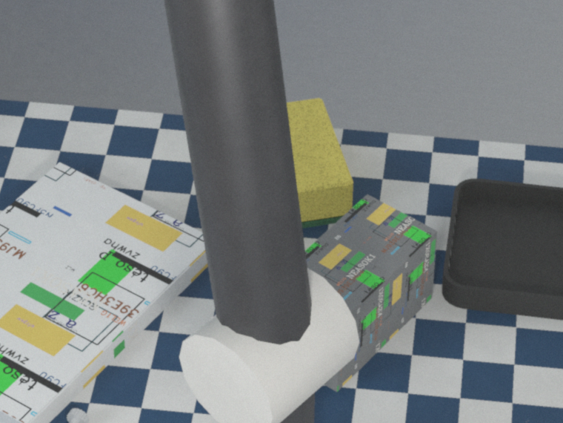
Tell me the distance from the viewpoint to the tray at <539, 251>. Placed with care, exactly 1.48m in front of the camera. 1.48m
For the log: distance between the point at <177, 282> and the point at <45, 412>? approx. 0.15m
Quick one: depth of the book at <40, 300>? approx. 1.42m
